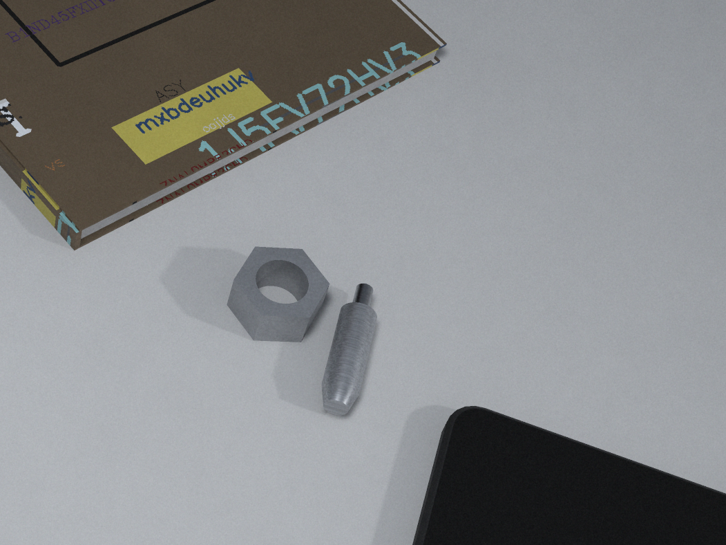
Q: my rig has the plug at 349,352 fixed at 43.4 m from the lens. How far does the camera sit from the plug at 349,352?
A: That 43.4 m doesn't fit this picture. I'd estimate 43.4 cm.
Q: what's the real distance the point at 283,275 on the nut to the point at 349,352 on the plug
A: 3.6 cm.
